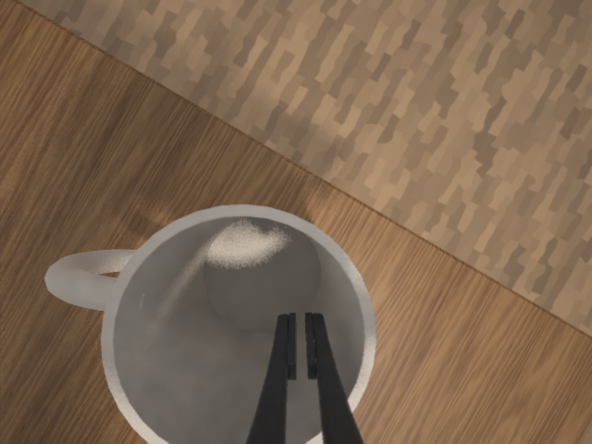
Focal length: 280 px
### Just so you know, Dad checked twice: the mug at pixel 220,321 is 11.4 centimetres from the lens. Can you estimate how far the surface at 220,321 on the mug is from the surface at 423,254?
9.1 centimetres

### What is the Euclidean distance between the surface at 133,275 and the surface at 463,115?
84.8 centimetres

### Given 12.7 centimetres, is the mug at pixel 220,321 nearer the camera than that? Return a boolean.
true

